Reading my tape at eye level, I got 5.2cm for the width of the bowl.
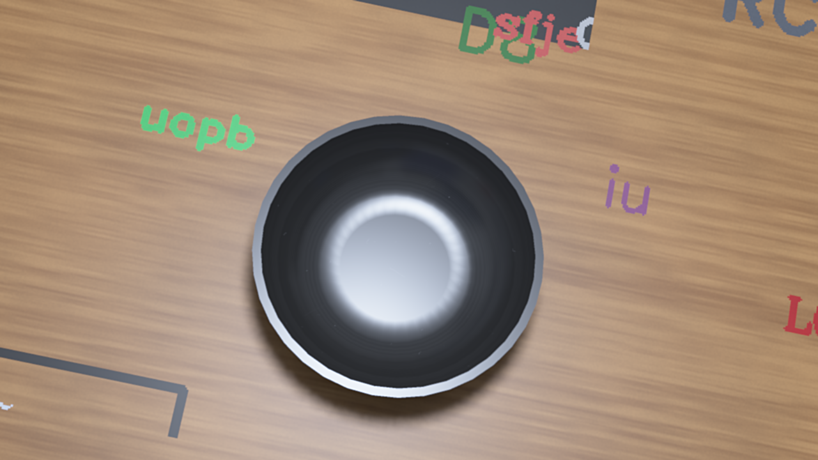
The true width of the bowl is 5.2cm.
